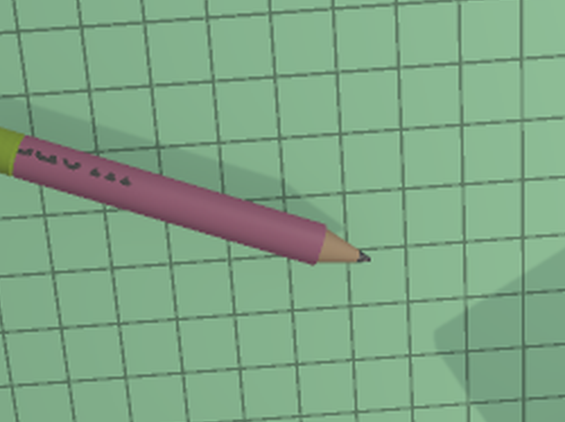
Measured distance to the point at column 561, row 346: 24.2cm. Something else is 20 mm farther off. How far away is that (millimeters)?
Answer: 262 mm
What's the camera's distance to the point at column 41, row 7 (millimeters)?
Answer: 220 mm
